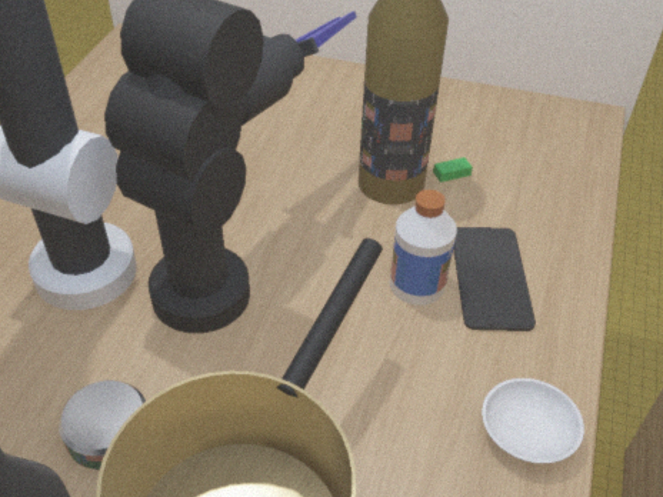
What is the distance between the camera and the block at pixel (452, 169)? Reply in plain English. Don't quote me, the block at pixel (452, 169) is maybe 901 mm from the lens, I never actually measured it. The block at pixel (452, 169) is at a depth of 997 mm.
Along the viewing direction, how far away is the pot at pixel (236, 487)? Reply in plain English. Relative to the camera, the pot at pixel (236, 487) sits at a depth of 678 mm.
